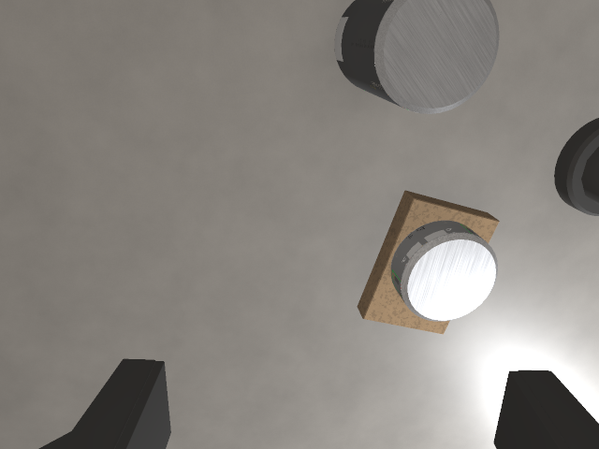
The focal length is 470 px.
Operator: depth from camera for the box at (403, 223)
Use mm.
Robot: 405
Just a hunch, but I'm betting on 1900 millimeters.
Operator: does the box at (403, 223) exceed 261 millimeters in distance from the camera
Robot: Yes
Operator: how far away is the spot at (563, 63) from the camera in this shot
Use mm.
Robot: 395
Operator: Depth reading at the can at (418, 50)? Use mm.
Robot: 263
